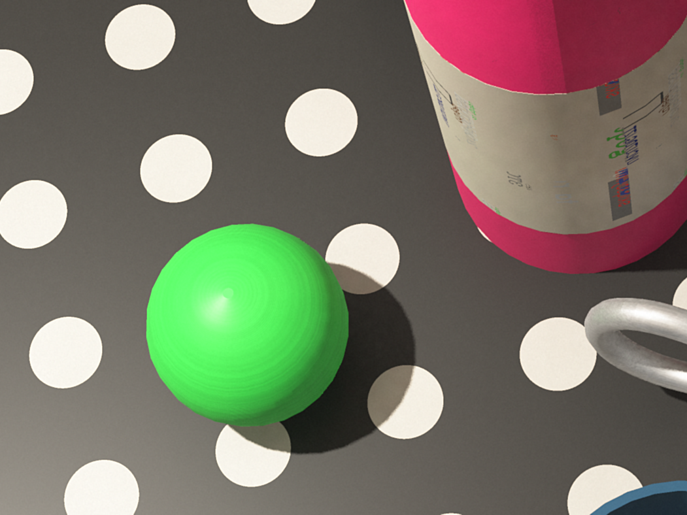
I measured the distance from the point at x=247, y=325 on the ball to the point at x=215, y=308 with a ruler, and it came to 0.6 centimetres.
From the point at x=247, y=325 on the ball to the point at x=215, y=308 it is 0.6 centimetres.
